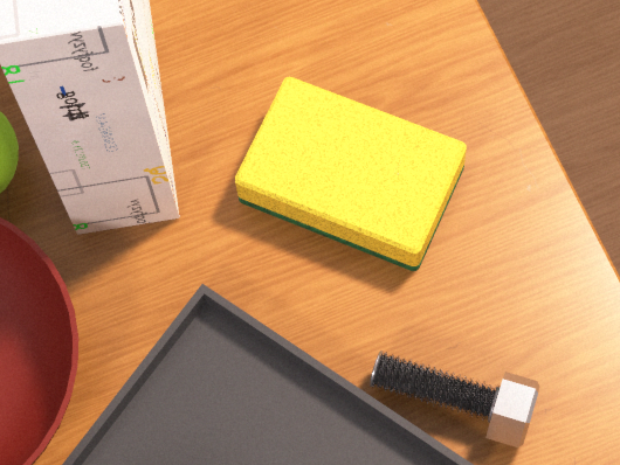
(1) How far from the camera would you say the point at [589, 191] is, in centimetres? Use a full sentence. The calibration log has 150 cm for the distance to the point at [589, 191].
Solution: Along the camera's viewing axis, the point at [589, 191] is 150 cm out.
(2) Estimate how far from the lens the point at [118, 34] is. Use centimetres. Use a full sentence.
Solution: The range from the camera to the point at [118, 34] is 56.5 cm.
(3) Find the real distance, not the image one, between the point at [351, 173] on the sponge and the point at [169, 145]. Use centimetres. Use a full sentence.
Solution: Measured point to point, the point at [351, 173] on the sponge and the point at [169, 145] are 8.5 cm apart.
